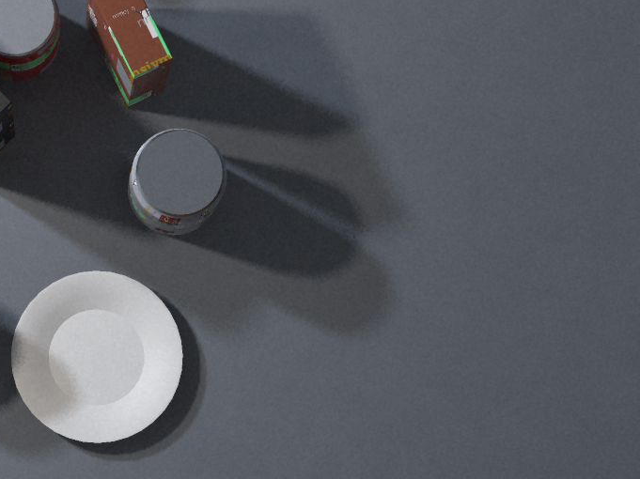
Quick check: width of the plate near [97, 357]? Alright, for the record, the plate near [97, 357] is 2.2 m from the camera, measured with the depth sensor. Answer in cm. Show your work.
Depth = 220.0 cm (given)
Endpoints: (36, 296), (157, 417)
Size in the image = sqrt((157 - 36)^2 + (417 - 296)^2) = 171 px
Focal length ≈ 2320 px
True size = depth * size in the image / focal length = 220.0 * 171 / 2320 = 16.2 cm
